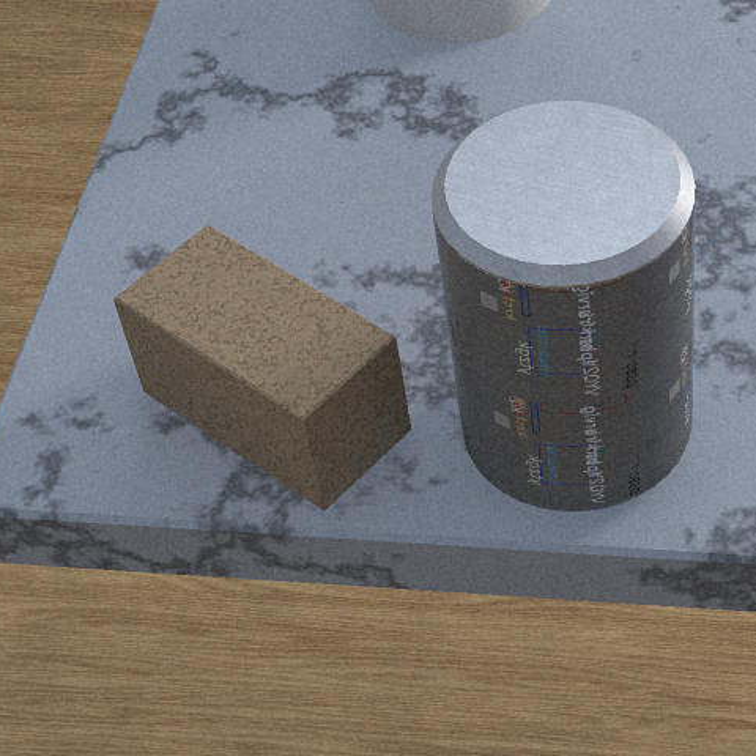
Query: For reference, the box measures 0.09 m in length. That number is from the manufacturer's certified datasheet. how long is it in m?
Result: 0.09
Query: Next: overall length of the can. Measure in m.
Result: 0.12
